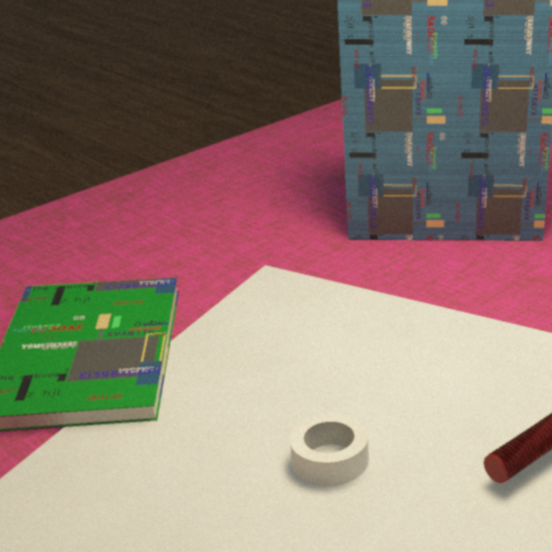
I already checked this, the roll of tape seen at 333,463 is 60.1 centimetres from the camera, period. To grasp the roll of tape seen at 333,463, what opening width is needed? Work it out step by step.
Depth ≈ 60.1 cm (as stated)
Endpoints: (291, 451), (368, 448)
Size in the image = √((368 - 291)² + (451 - 448)²) = 77 px
Focal length ≈ 980 px
Real size = depth × size in the image / focal length = 60.1 × 77 / 980 = 4.7 cm
